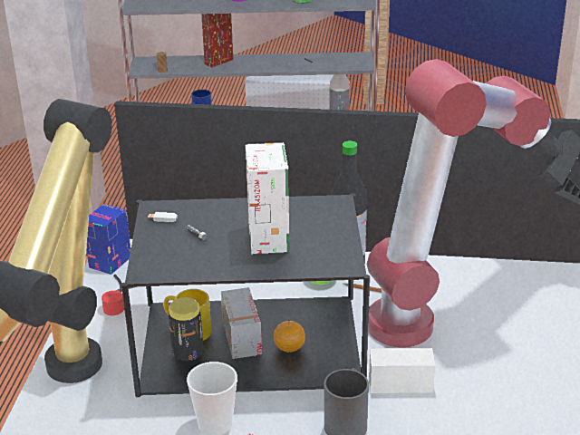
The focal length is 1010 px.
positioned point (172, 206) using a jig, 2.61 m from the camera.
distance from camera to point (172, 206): 2.61 m
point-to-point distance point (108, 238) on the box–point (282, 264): 0.71 m
